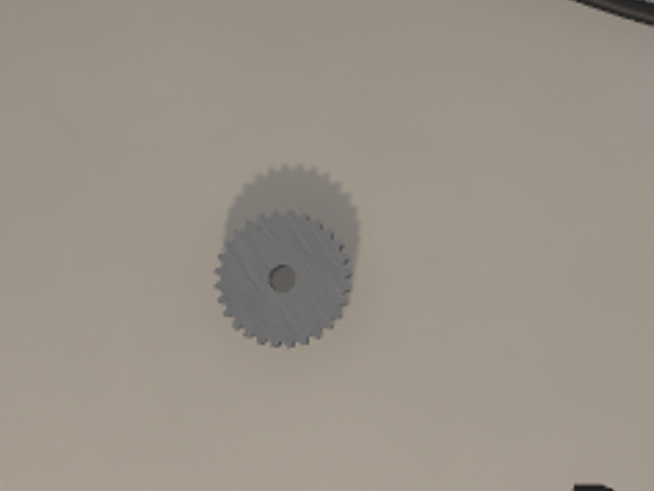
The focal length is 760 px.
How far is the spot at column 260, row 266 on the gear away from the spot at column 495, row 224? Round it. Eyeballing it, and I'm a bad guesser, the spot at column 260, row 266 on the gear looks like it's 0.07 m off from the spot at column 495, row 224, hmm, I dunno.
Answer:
About 0.06 m.
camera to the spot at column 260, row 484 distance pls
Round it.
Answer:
Roughly 0.2 m.
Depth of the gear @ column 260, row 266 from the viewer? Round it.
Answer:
0.2 m, roughly.
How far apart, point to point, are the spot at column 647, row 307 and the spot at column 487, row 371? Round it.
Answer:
Somewhere around 0.04 m.
